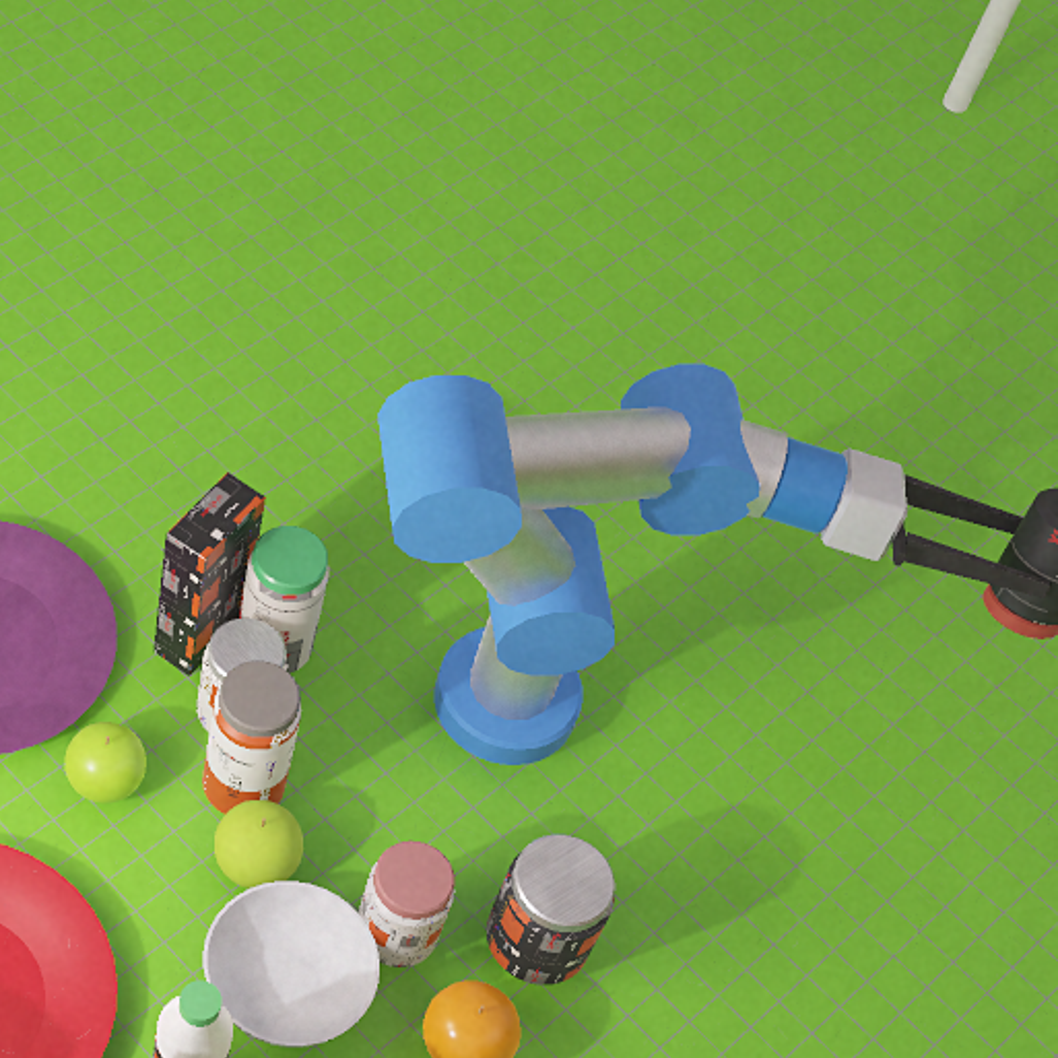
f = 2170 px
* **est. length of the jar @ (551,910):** 0.12 m
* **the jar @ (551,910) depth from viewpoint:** 1.68 m
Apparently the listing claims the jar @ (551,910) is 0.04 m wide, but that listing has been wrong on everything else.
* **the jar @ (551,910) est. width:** 0.08 m
